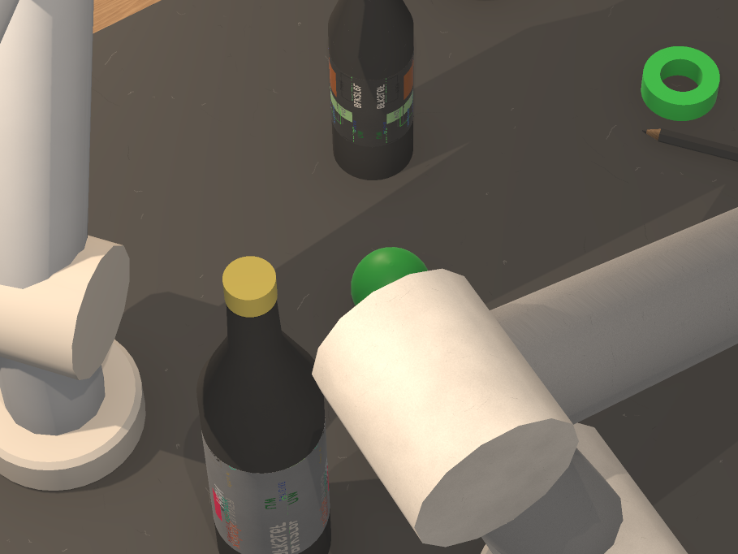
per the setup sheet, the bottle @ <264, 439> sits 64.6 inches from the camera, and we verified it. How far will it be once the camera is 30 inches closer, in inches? That would be 34.6 inches.
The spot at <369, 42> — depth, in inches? In camera coordinates, the spot at <369, 42> has a depth of 75.3 inches.
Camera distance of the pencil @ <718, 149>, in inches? The pencil @ <718, 149> has a depth from the camera of 81 inches.
